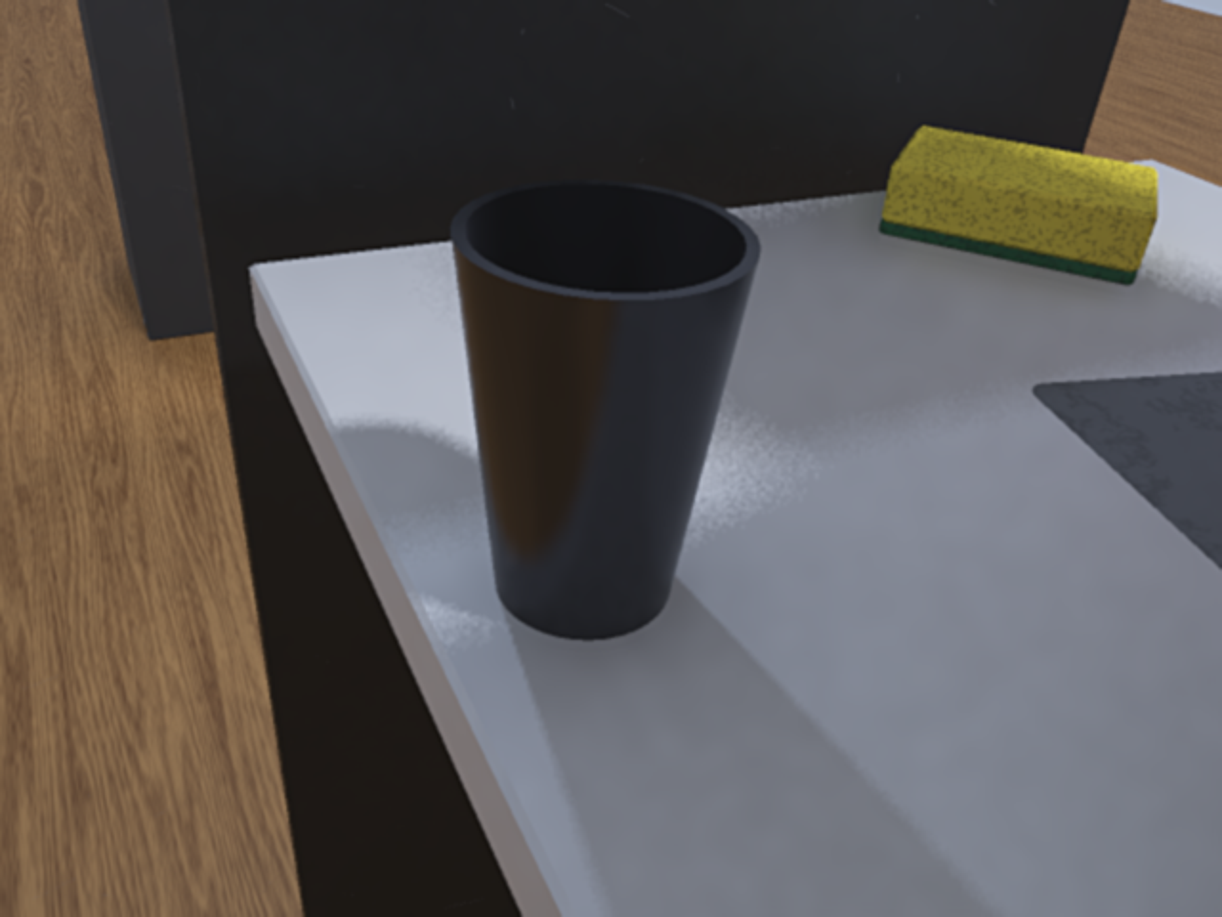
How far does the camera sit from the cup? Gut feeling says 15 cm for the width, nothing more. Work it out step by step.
Physical span ≈ 5.4 cm
Opposite edges: (476, 422), (722, 391)
Apparent span = √((722 − 476)² + (422 − 391)²) = 248 px
Focal length ≈ 1080 px
Depth = focal length × physical span / apparent span = 1080 × 5.4 / 248 = 23.5 cm
